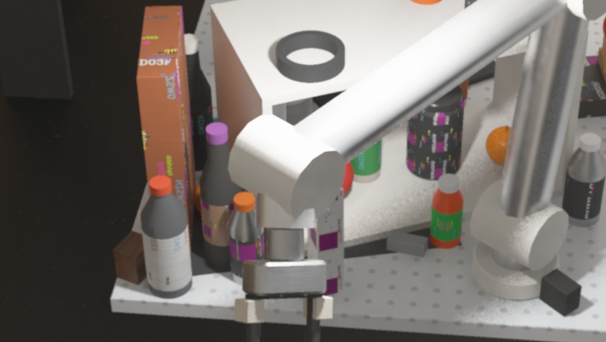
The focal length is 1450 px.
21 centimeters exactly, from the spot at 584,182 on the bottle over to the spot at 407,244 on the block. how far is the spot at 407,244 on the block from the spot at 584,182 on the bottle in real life 21 centimeters.
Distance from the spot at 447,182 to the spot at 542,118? 17 centimeters.
